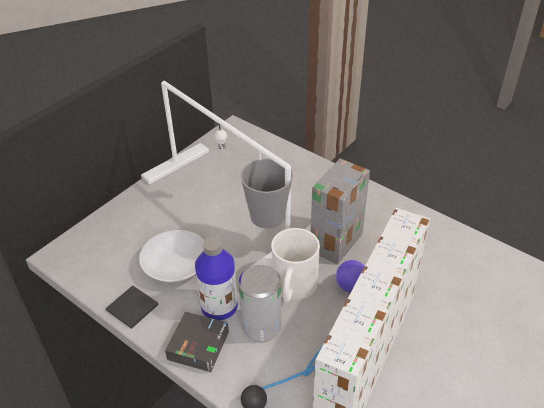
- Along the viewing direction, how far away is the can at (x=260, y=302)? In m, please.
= 0.97
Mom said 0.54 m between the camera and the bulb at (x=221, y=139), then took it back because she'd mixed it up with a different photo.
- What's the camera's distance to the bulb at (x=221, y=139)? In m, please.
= 1.158
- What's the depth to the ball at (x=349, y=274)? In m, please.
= 1.08
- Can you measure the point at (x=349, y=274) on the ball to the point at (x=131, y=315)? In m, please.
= 0.377
